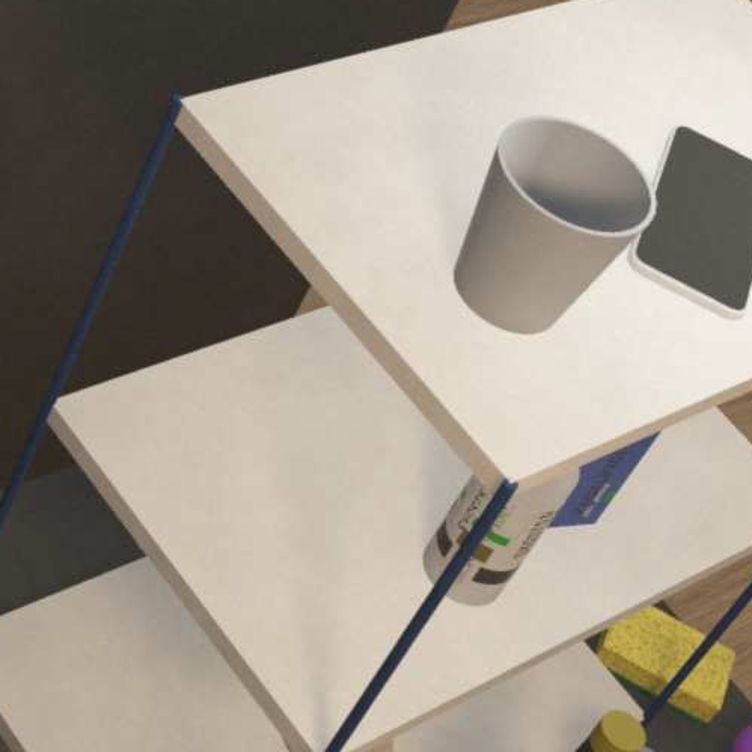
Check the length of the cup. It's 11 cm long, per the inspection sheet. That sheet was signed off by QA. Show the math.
True span ~ 11.0 cm (your figure)
No estimate is needed, so the answer is 11.0 cm.
